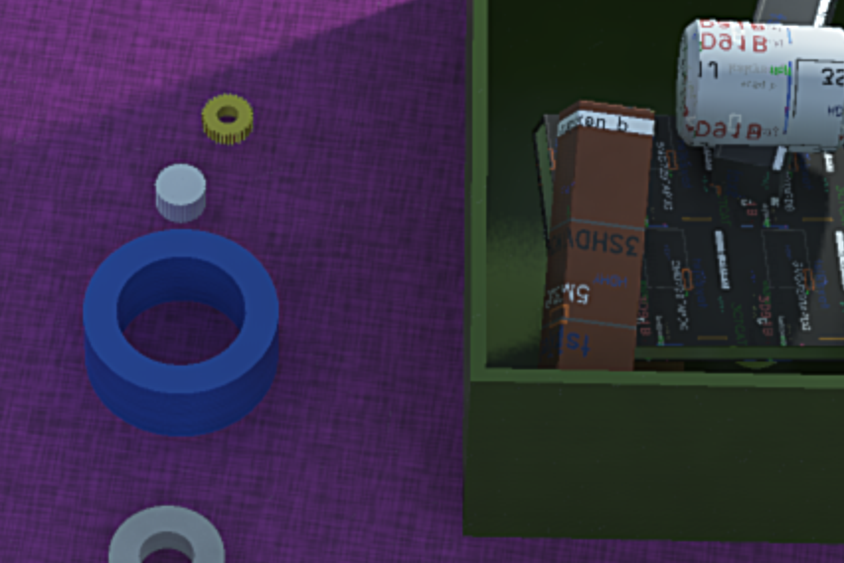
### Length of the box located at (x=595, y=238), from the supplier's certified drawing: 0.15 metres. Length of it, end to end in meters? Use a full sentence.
The span of the box located at (x=595, y=238) along its longest direction is 0.15 metres.

